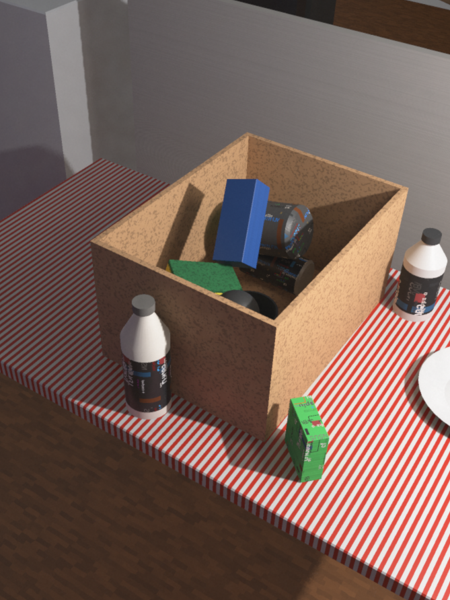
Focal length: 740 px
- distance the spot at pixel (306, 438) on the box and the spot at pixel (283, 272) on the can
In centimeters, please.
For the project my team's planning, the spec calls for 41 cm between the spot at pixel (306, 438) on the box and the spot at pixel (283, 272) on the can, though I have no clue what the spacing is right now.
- 39 cm.
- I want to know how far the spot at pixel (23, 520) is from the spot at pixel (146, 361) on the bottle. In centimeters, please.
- 115 cm.
